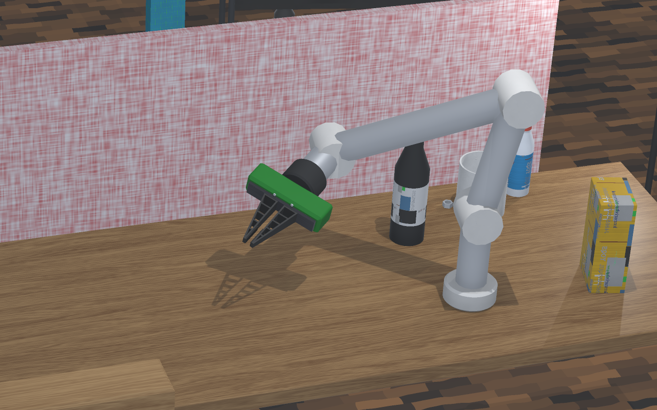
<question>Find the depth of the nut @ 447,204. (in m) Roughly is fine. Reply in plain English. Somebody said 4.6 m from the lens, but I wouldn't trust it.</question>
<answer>Relative to the camera, the nut @ 447,204 sits at a depth of 4 m.</answer>
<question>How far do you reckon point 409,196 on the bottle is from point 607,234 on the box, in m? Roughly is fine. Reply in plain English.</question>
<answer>Measured in 3D, the distance from point 409,196 on the bottle to point 607,234 on the box is 0.3 m.</answer>
